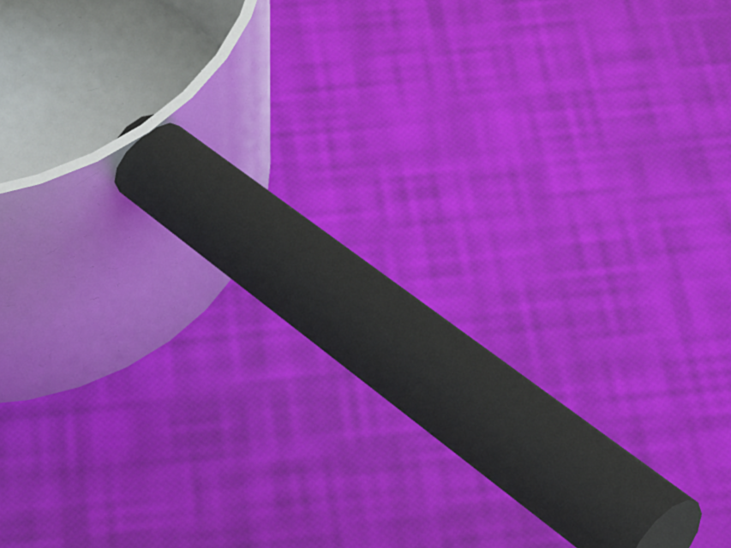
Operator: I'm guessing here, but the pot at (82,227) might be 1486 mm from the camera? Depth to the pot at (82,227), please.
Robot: I'd estimate 507 mm.
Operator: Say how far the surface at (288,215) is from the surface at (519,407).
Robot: 80 mm or so.
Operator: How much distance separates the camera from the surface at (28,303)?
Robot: About 524 mm from the camera.
